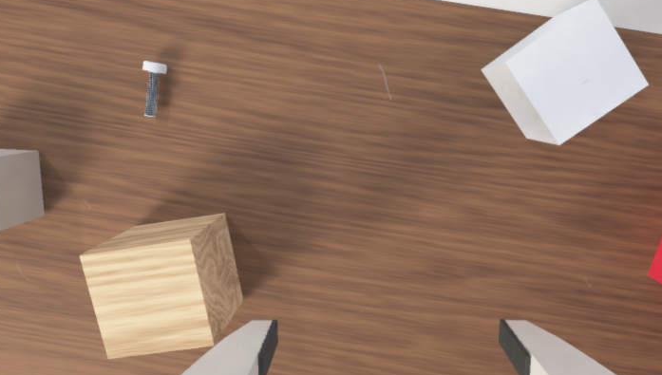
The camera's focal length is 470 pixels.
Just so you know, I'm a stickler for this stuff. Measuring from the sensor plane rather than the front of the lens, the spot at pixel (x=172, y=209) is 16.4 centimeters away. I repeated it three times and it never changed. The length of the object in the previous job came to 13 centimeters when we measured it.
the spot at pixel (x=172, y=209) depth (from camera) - 16.4 centimeters
